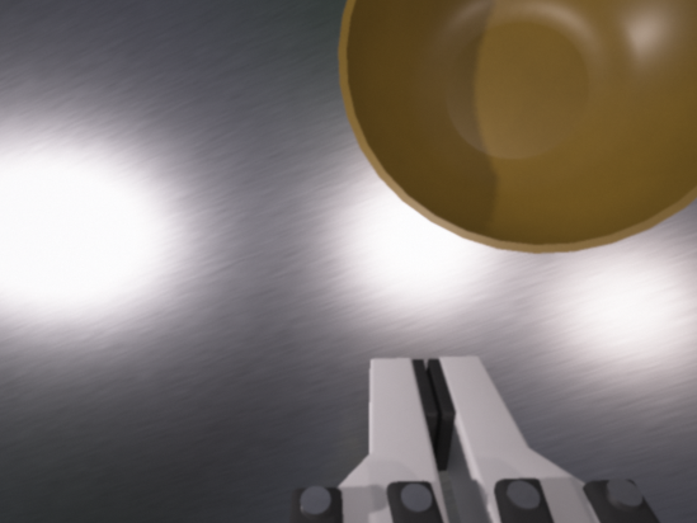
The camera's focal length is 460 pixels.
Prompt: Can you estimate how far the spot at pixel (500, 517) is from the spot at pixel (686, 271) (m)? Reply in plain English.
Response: Roughly 0.177 metres.

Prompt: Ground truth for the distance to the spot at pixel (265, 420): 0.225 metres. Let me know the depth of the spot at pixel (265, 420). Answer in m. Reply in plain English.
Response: According to the information above, 0.225 metres.

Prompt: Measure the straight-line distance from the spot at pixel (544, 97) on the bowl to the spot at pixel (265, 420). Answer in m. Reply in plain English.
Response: 0.2 metres

